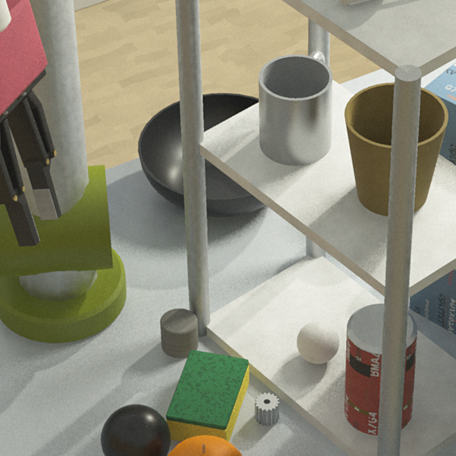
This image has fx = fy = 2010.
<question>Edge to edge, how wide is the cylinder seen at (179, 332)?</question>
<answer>about 0.04m</answer>
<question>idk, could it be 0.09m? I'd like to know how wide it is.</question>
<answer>about 0.04m</answer>
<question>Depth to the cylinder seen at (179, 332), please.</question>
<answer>about 2.01m</answer>
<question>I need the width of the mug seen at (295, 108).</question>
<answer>about 0.07m</answer>
